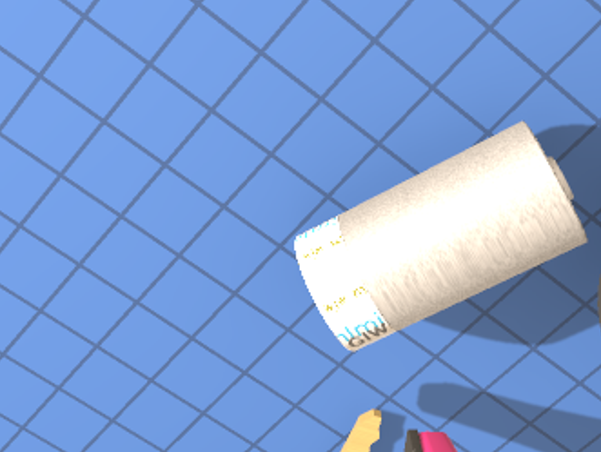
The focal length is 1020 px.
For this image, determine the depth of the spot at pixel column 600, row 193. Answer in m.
0.217 m.

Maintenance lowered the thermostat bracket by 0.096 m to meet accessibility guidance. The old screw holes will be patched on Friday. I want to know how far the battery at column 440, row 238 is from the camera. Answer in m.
0.192 m.

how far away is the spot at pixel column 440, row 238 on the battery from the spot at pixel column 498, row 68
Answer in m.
0.037 m.

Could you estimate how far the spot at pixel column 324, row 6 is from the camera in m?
0.194 m.

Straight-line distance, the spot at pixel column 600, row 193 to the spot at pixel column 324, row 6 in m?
0.07 m.

